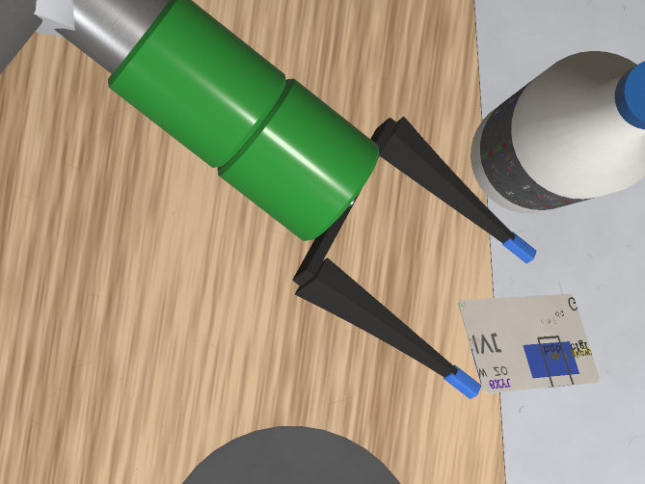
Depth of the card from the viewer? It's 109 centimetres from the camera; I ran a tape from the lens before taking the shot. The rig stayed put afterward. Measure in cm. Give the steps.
Depth = 109.0 cm (from the question)
There's nothing to calculate: the depth is 109.0 cm.
